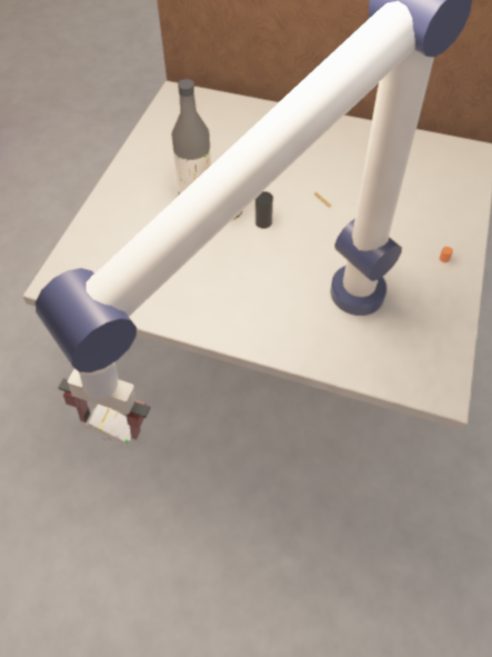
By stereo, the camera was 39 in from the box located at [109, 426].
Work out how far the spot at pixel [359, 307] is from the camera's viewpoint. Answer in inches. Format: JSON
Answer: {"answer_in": 49.5}
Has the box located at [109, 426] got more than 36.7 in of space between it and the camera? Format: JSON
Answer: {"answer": true}
